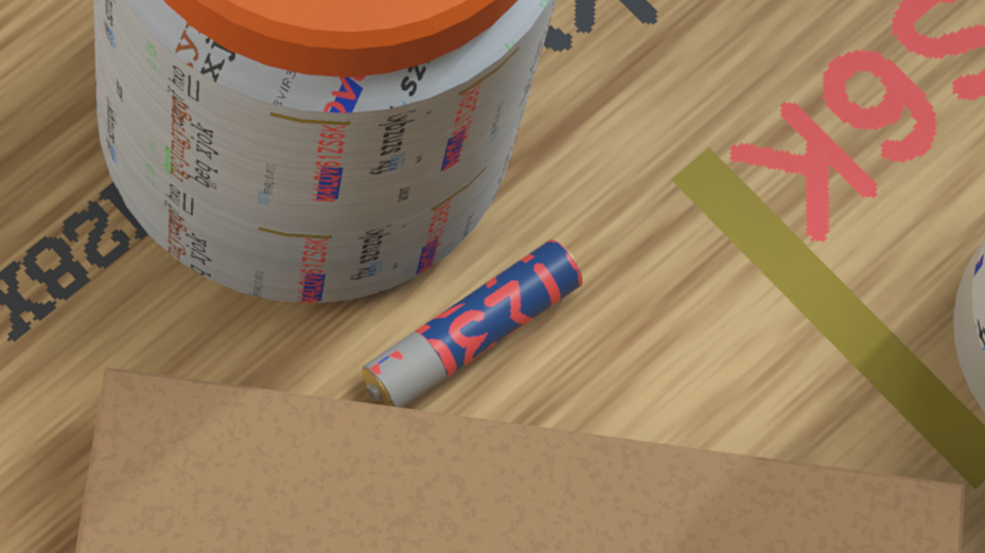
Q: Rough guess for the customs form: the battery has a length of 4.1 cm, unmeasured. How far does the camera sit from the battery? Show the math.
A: Physical size ≈ 4.6 cm
Edges: (370, 395), (572, 257)
Size in pixels = √((572 − 370)² + (395 − 257)²) = 245 px
Focal length ≈ 3240 px
Distance = focal length × physical size ÷ size in pixels = 3240 × 4.6 ÷ 245 = 60.8 cm
